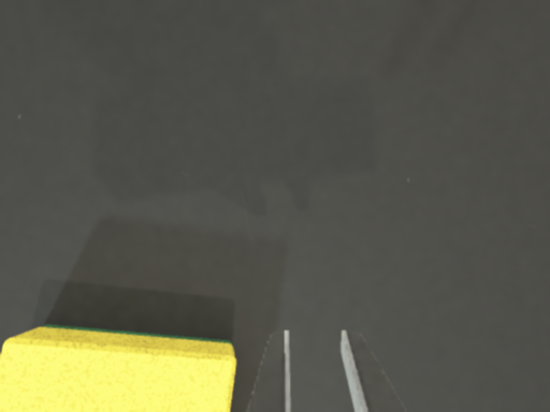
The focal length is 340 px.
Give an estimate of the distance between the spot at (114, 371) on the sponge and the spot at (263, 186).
4.8 inches
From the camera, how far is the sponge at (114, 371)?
5.8 inches
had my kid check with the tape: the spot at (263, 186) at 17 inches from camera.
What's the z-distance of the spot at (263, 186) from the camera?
17 inches
